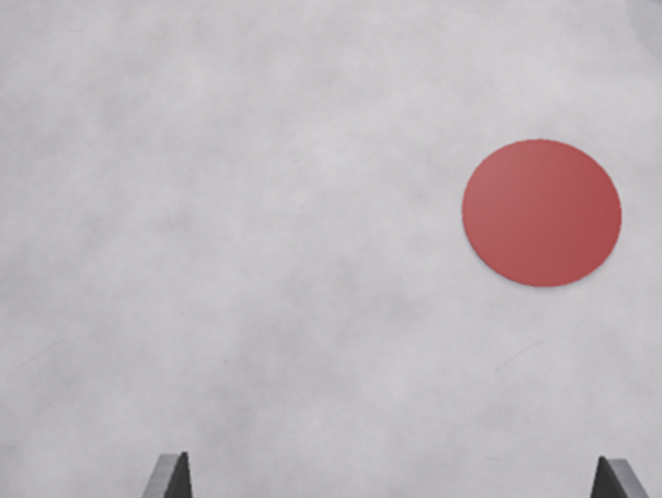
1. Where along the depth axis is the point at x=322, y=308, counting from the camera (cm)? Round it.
About 37 cm
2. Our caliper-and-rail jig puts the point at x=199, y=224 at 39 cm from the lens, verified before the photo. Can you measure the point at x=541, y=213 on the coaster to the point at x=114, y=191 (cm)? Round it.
About 28 cm
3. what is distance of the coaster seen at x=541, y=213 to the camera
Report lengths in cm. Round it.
About 36 cm
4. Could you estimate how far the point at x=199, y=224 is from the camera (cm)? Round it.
39 cm
